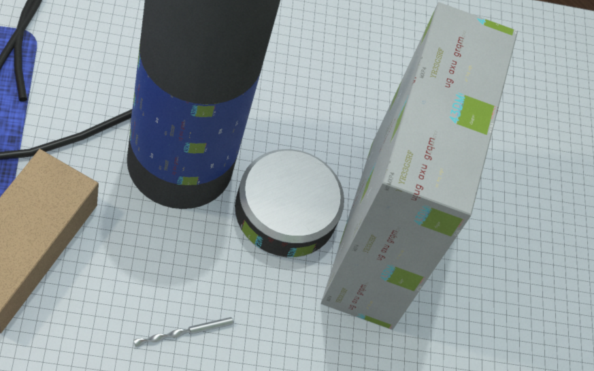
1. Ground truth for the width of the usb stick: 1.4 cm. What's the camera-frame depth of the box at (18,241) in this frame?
83.2 cm
